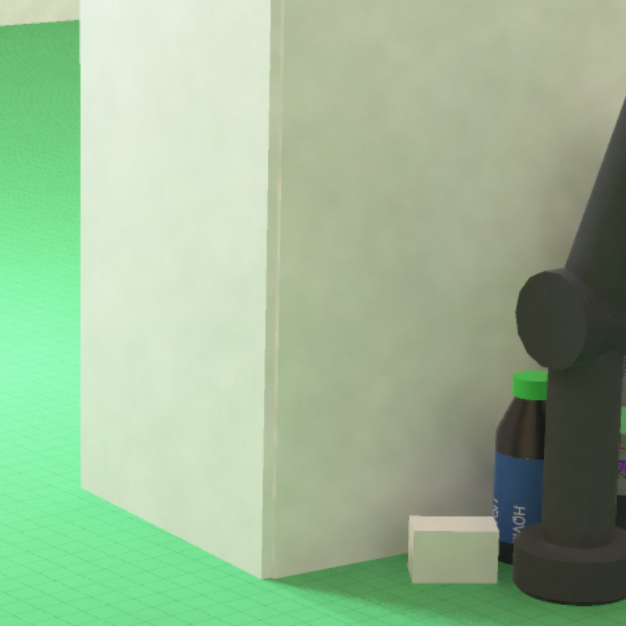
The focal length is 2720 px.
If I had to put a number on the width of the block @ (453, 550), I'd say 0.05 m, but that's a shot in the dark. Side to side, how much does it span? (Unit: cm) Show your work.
Distance ≈ 181.2 cm
Edge pixels: (408, 549), (497, 549)
Span in pixels = 497 − 408 = 89 px
Actual span = distance × span in pixels ÷ focal length = 181.2 × 89 ÷ 2720 = 5.9 cm
